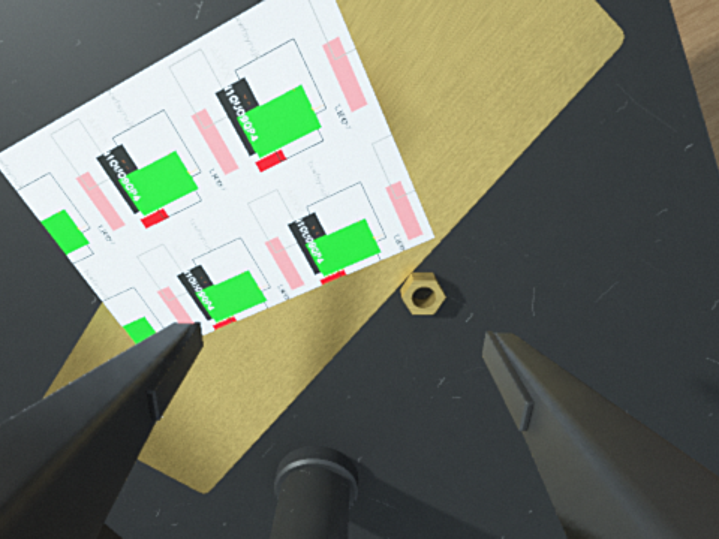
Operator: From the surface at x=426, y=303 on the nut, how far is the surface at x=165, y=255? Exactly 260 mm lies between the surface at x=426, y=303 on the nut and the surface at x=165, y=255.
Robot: It's 260 mm, as stated.
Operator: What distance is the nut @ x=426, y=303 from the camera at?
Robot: The camera is 423 mm from the nut @ x=426, y=303.
